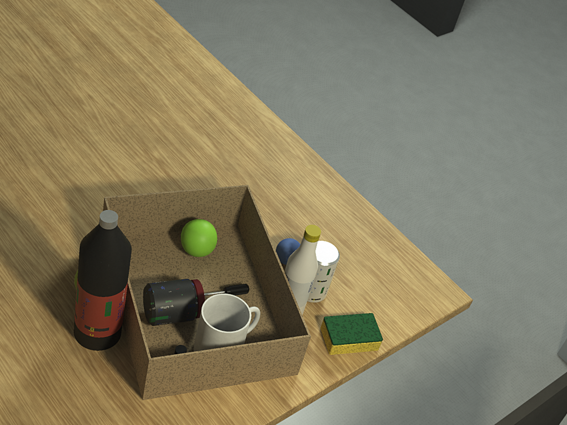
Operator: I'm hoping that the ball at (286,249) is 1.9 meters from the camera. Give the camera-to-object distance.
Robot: 1.99 meters
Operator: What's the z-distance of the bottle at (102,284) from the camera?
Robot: 1.66 meters
